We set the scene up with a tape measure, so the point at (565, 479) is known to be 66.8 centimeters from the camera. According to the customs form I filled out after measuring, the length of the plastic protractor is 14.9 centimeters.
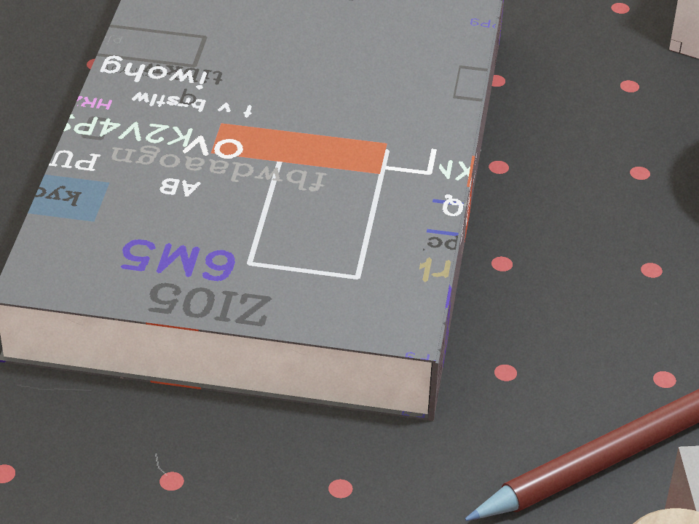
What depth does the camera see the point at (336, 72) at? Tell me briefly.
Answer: The point at (336, 72) sits 80.1 centimeters from the camera.
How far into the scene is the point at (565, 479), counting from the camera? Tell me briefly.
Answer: The point at (565, 479) is at a depth of 66.8 centimeters.
